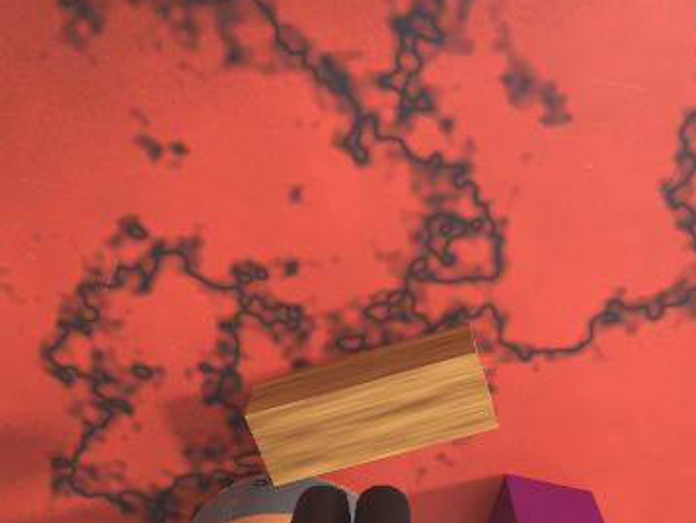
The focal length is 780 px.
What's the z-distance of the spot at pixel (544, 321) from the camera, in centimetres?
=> Depth: 23.2 centimeters.
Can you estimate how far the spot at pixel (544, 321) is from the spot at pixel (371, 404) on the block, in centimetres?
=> Straight line: 5.9 centimeters.
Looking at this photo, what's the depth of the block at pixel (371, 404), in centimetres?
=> 22.1 centimeters.
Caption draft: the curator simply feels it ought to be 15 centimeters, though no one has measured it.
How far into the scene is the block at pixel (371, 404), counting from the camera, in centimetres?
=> Estimated at 22.1 centimeters.
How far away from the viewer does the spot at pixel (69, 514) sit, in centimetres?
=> That's 26.2 centimeters.
